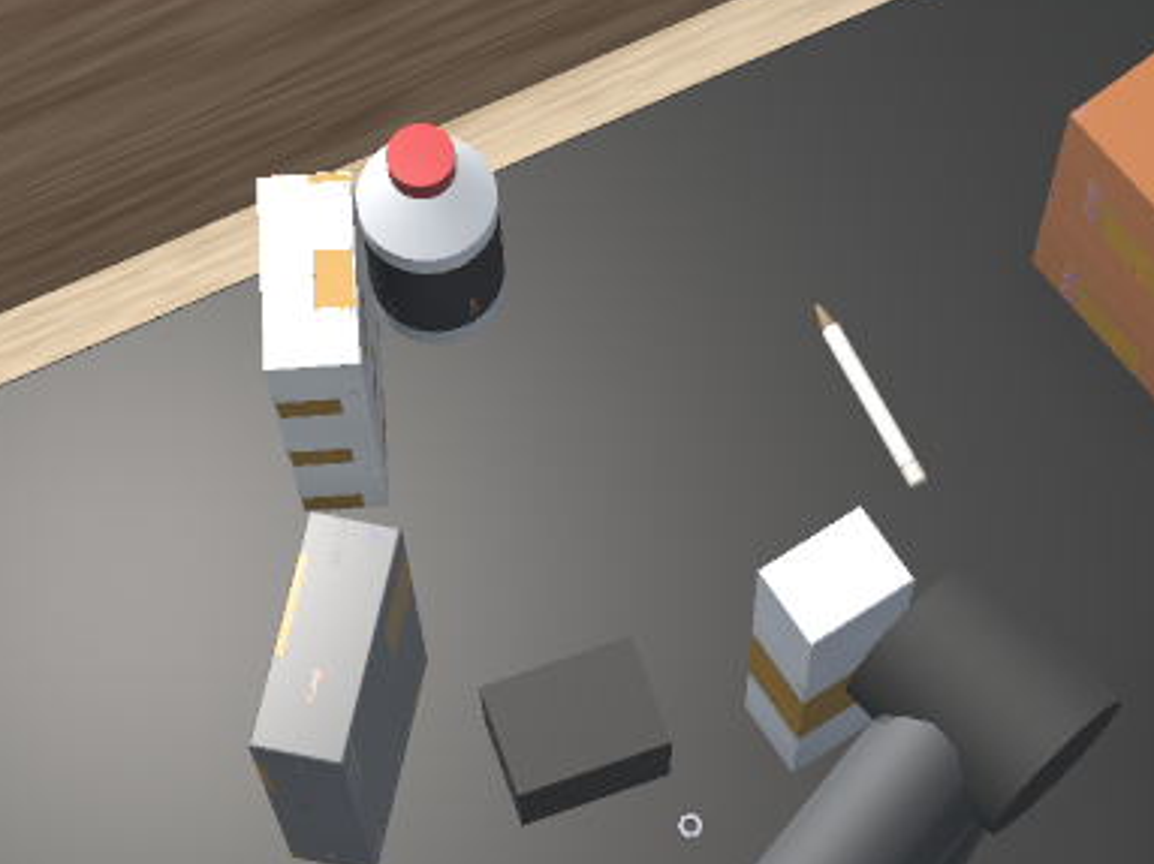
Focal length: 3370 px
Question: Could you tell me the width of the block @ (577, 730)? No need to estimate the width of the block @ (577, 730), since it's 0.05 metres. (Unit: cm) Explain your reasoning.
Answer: True span ~ 5.0 cm (given)
There's nothing to calculate: the width is 5.0 cm.
